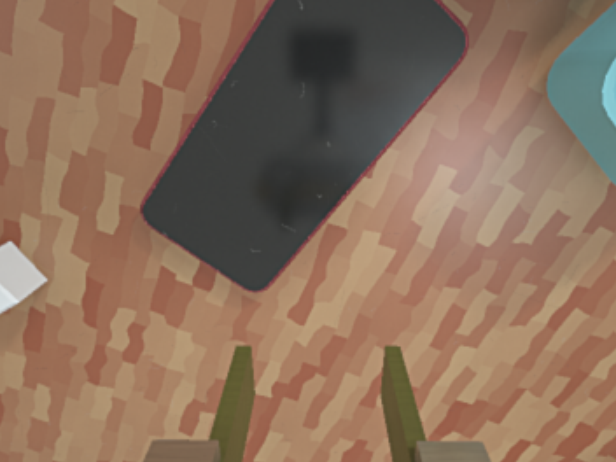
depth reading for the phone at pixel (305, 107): 18.3 centimeters
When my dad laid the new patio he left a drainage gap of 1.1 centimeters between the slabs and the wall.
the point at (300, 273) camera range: 22.1 centimeters
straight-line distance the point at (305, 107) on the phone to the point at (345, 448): 21.6 centimeters
